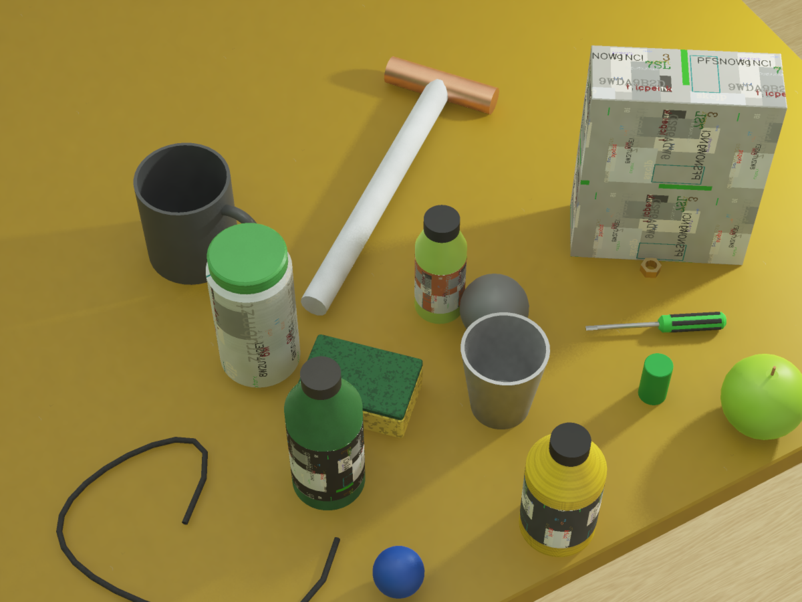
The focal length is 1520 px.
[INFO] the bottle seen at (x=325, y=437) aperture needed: 57 millimeters
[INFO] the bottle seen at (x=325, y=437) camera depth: 1130 millimeters
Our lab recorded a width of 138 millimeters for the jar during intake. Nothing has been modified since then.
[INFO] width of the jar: 138 millimeters
